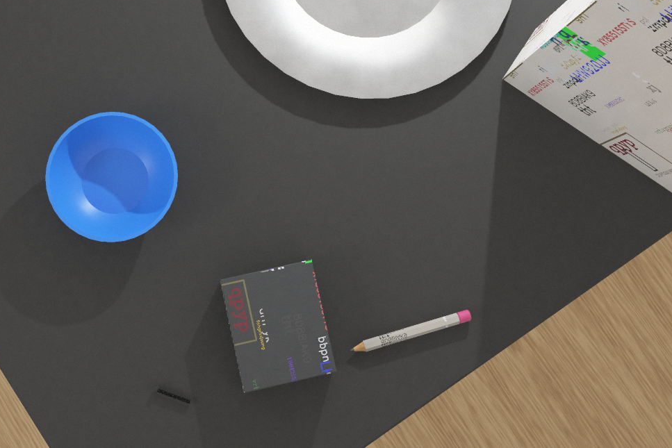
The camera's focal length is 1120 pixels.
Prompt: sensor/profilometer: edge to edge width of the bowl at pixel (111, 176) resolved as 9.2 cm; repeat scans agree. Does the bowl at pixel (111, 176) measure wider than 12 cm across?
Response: No

